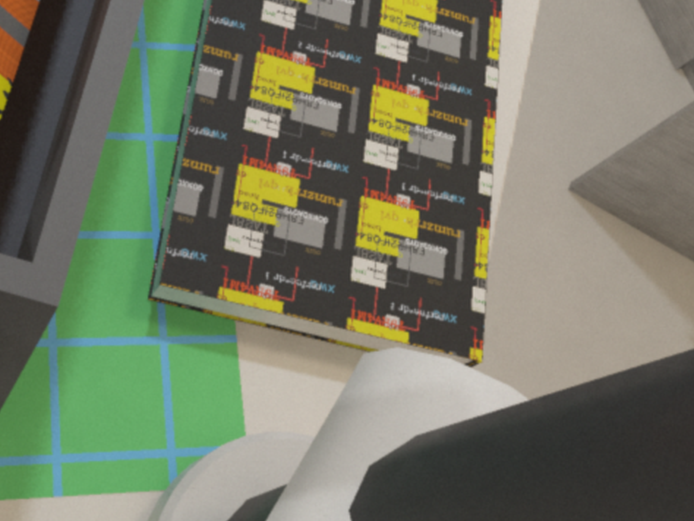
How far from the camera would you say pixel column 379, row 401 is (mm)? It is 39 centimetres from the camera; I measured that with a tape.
390 mm

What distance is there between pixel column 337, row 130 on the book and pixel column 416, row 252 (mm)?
76 mm

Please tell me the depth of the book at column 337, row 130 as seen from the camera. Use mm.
600 mm

